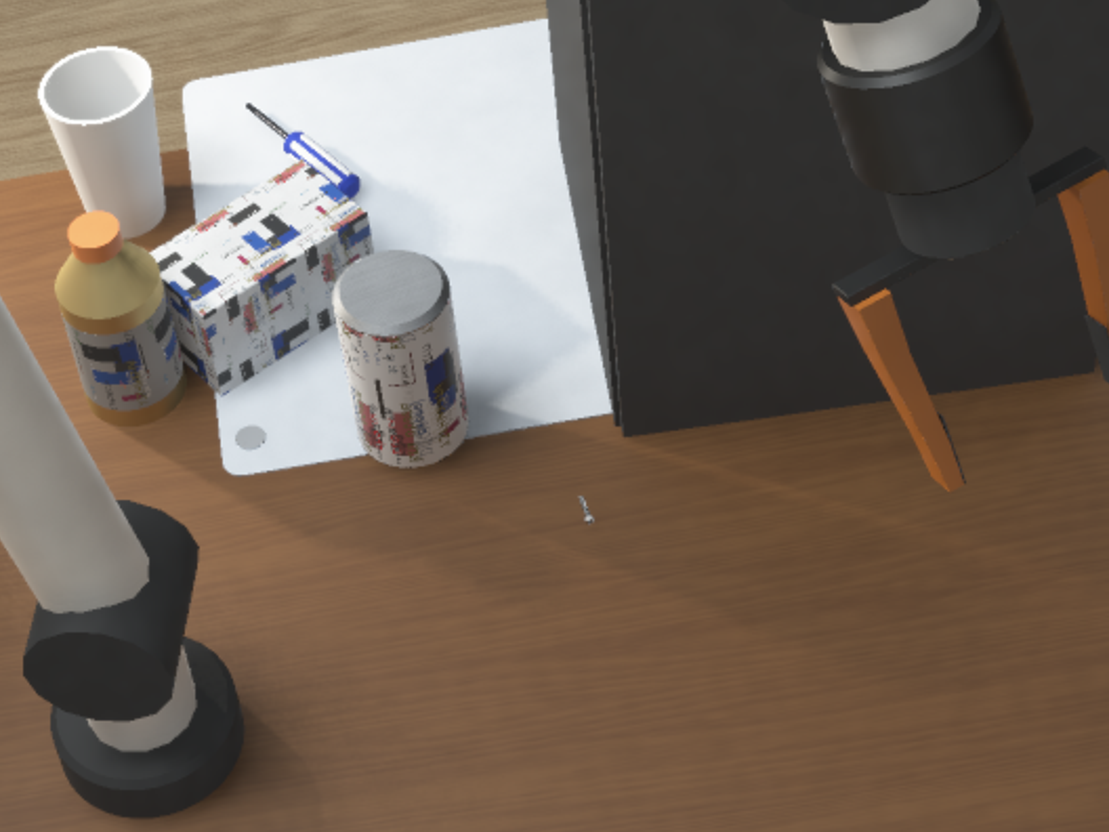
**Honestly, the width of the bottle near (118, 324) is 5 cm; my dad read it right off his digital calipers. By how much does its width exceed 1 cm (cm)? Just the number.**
4

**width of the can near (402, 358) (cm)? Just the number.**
5

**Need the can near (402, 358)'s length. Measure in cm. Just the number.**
11

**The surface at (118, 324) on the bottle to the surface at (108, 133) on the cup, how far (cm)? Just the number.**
13

